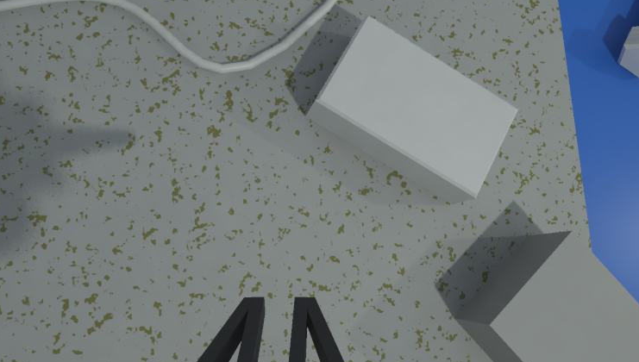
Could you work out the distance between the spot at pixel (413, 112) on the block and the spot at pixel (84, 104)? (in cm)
13.6 centimetres
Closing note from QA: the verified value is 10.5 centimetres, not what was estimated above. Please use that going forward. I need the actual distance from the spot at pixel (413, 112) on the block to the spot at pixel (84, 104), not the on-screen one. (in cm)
10.5 centimetres
